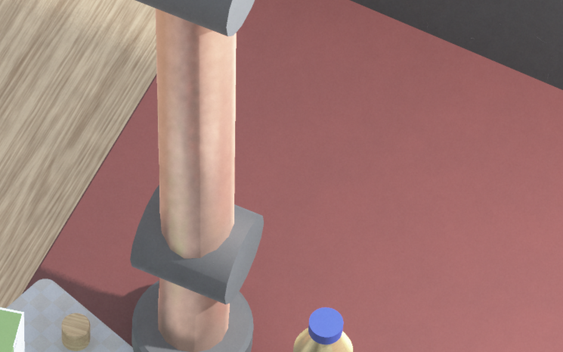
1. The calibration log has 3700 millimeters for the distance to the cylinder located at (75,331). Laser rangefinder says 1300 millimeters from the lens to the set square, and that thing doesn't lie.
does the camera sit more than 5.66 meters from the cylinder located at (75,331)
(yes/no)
no
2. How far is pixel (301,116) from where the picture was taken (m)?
approximately 3.87 meters
